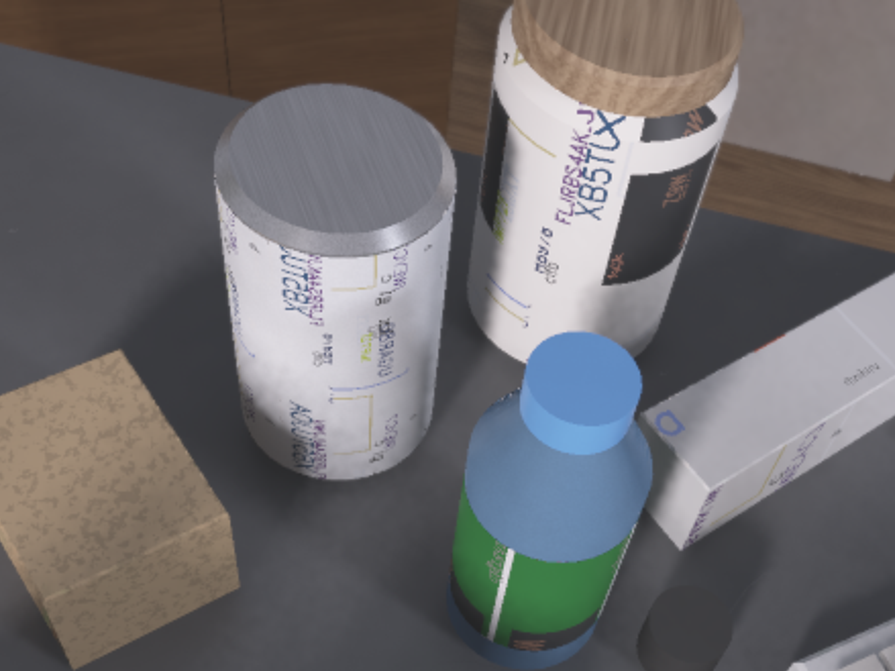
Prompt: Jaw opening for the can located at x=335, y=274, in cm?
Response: The span of the can located at x=335, y=274 from edge to edge is 6.3 centimetres.

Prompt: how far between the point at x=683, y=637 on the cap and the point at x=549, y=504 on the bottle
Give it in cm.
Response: As the crow flies, the point at x=683, y=637 on the cap to the point at x=549, y=504 on the bottle is 9.3 centimetres.

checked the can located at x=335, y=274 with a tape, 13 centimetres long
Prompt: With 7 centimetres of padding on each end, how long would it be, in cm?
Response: It works out to 27 centimetres.

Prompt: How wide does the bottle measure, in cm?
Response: The physical width of the bottle comes out to 4.9 centimetres.

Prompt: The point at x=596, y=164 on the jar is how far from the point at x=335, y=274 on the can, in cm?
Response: The straight-line distance between the point at x=335, y=274 on the can and the point at x=596, y=164 on the jar is 9 centimetres.

